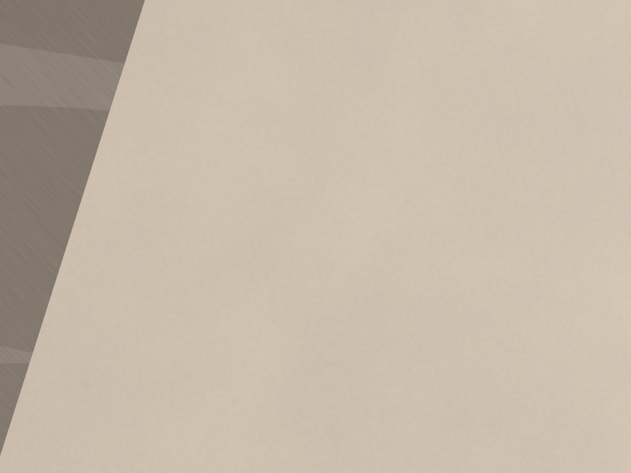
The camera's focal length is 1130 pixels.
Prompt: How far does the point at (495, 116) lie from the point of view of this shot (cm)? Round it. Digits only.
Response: 20

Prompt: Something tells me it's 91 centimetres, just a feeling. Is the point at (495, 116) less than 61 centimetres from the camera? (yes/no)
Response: yes

